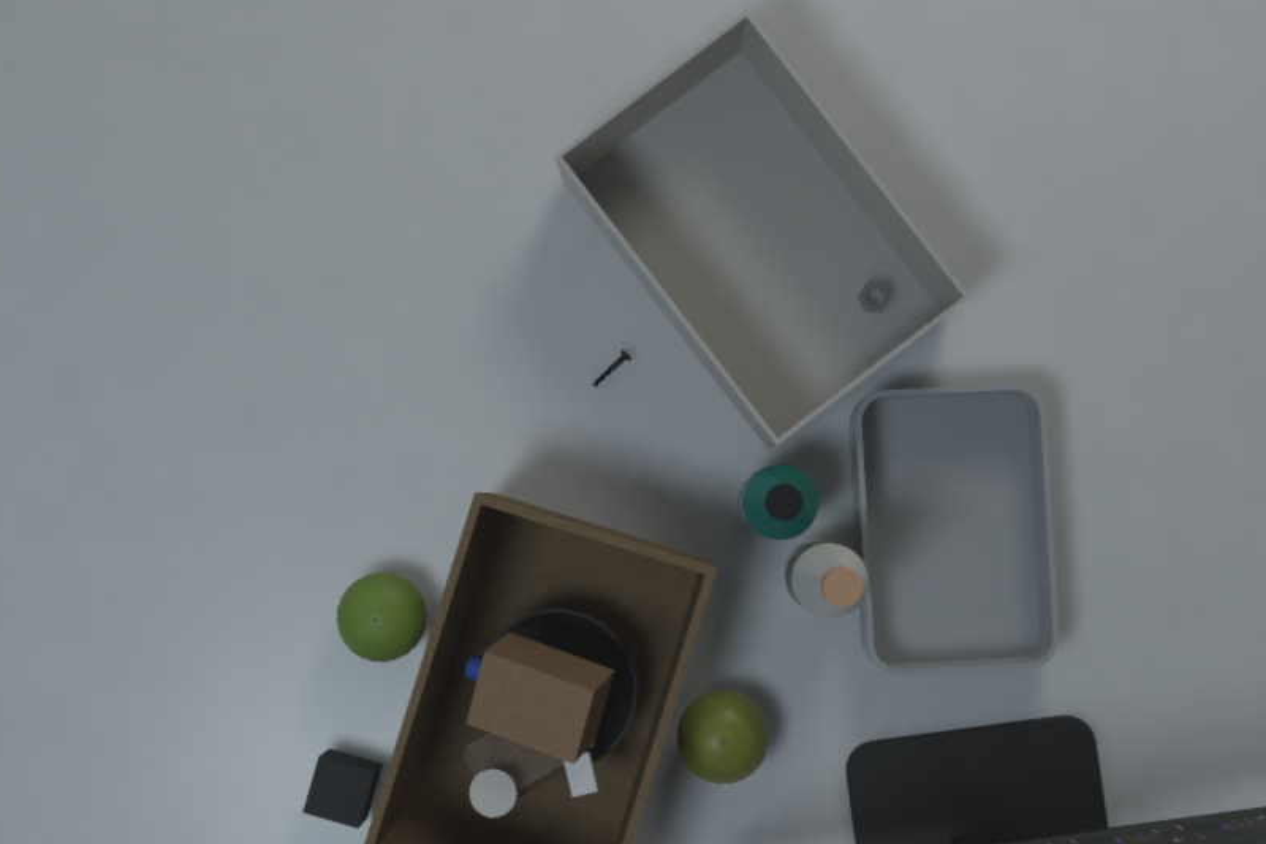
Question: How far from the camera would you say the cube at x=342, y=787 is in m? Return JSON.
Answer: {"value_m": 1.52}

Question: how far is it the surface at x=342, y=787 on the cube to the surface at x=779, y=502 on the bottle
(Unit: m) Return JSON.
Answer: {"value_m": 0.45}

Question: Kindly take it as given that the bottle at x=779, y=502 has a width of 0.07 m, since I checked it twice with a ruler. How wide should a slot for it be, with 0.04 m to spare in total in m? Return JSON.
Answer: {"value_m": 0.11}

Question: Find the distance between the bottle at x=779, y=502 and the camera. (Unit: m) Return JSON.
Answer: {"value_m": 1.55}

